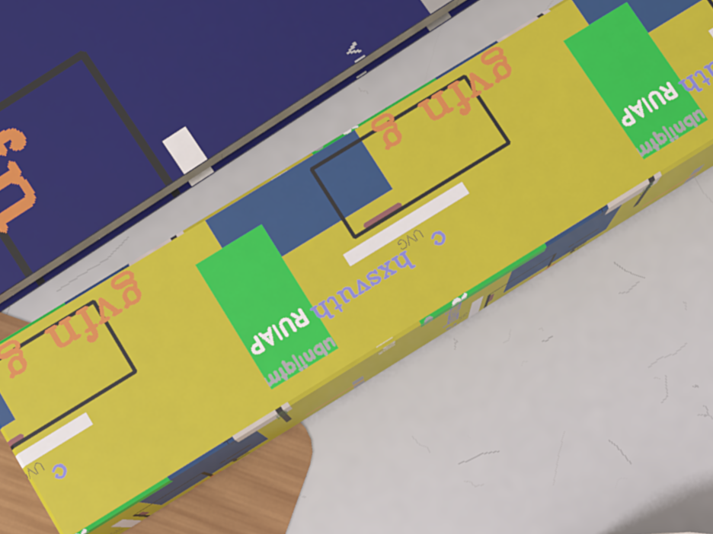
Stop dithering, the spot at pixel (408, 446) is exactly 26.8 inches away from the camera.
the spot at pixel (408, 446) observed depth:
26.8 inches
